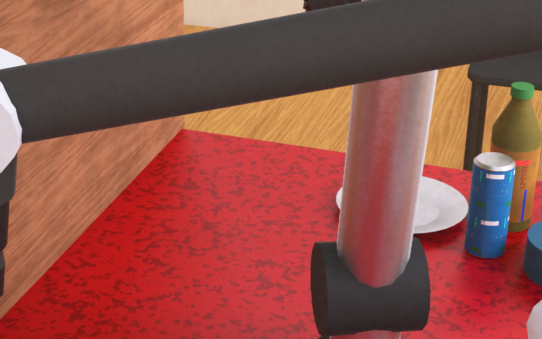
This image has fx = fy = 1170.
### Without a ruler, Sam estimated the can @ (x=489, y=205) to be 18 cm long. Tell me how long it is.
14 cm

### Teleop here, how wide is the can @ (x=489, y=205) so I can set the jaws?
5 cm

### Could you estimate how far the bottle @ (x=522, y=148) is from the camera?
154 cm

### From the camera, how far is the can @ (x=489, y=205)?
149 cm

